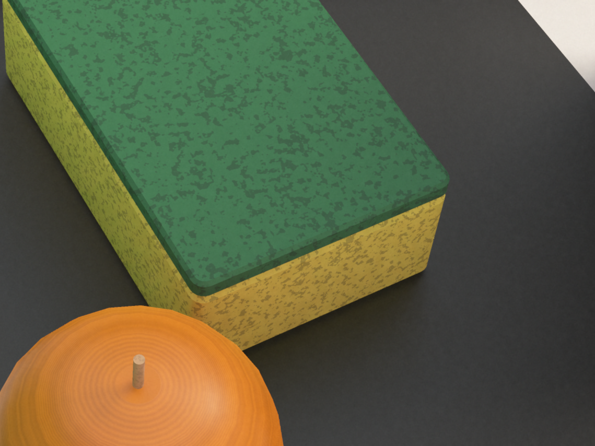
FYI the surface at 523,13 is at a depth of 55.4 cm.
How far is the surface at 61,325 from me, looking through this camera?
approximately 47.5 cm
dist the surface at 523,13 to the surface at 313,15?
approximately 9 cm
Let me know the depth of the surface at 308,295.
approximately 46.9 cm
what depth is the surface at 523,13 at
55.4 cm
